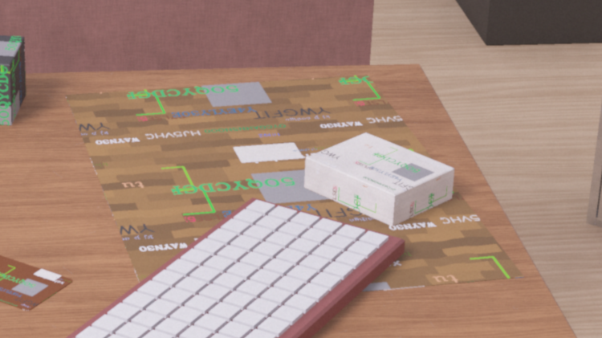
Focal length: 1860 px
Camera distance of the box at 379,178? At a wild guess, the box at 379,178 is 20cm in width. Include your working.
Actual size ≈ 10.5 cm
Edges: (315, 153), (439, 203)
Size in the image = √((439 − 315)² + (203 − 153)²) = 134 px
Depth = focal length × actual size ÷ size in the image = 1860 × 10.5 ÷ 134 = 145.7 cm
